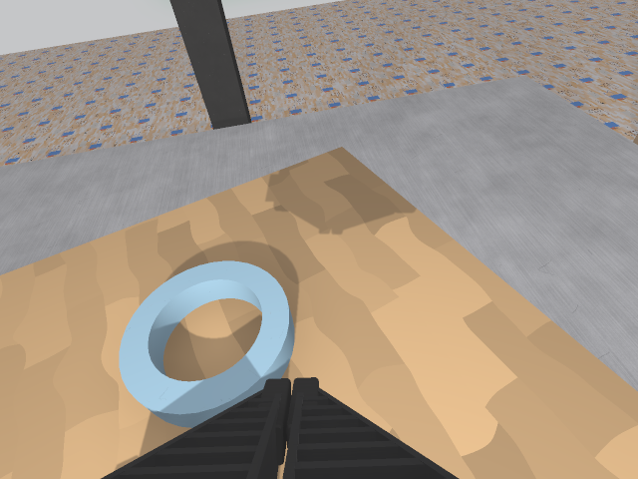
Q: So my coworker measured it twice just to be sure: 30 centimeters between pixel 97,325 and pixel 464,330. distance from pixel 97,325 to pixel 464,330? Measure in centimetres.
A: 30
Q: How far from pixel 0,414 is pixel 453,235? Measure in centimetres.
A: 38.8
